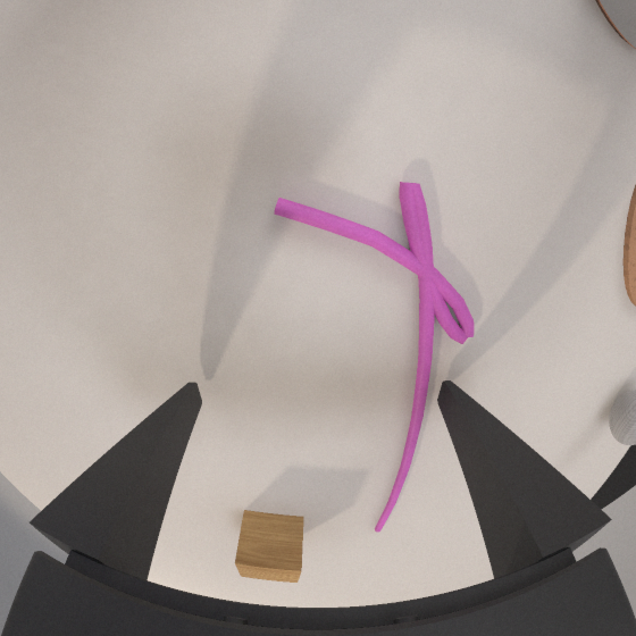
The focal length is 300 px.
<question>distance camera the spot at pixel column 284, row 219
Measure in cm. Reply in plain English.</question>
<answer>9.5 centimetres or so.</answer>
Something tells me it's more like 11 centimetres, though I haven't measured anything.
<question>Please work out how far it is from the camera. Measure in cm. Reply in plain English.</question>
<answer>The depth is 9.5 centimetres.</answer>
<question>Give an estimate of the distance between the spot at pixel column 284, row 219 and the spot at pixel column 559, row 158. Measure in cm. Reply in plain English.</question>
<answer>They're about 11.3 centimetres apart.</answer>
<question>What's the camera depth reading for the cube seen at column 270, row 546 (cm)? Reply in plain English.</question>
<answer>That's 16.2 centimetres.</answer>
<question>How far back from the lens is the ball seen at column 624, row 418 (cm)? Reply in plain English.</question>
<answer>Looks like 12.1 centimetres.</answer>
